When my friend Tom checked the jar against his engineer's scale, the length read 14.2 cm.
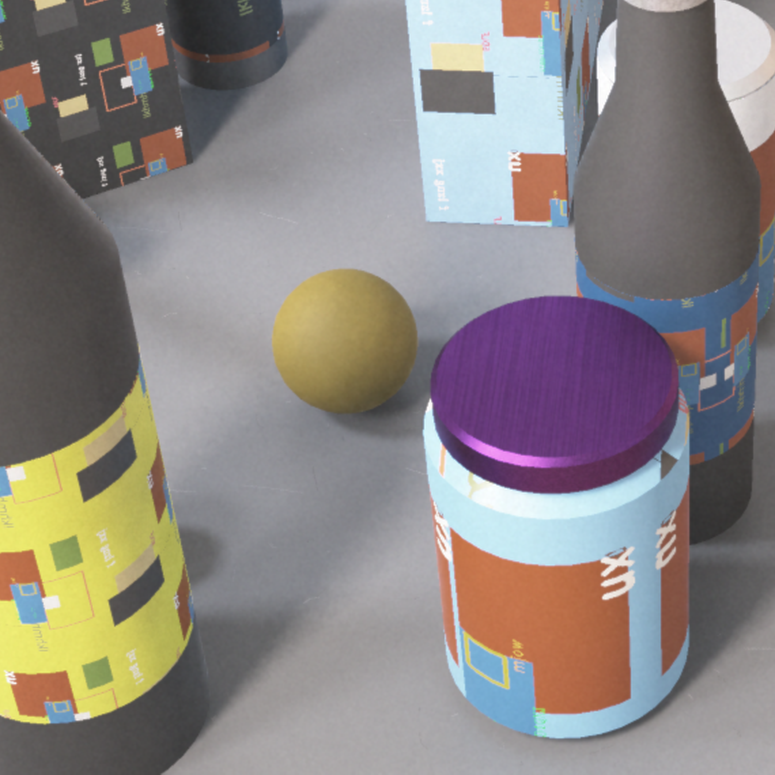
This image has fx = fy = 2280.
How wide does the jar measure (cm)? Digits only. 7.7
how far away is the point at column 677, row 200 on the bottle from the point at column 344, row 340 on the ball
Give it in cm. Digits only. 16.8
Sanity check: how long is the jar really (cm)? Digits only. 14.2
